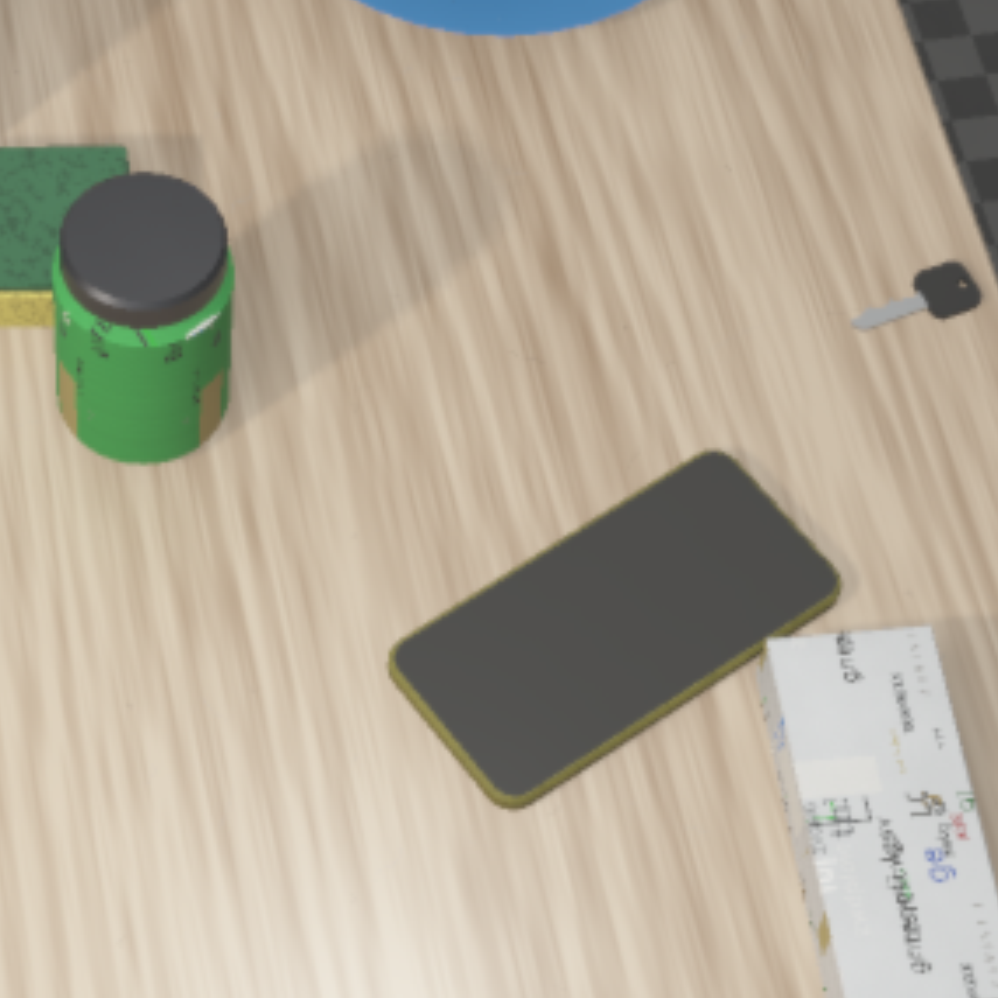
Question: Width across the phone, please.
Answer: 74 millimeters

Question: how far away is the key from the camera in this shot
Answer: 1258 millimeters

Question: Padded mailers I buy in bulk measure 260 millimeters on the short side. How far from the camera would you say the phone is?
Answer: 1175 millimeters

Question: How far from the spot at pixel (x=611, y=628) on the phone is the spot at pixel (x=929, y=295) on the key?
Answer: 191 millimeters

